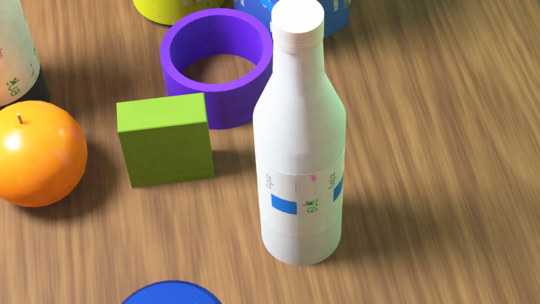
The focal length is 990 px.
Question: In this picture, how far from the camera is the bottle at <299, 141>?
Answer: about 616 mm

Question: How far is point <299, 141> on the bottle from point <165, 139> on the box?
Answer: about 153 mm

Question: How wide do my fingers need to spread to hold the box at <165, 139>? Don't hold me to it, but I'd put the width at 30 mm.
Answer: about 65 mm

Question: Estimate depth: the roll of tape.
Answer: about 846 mm

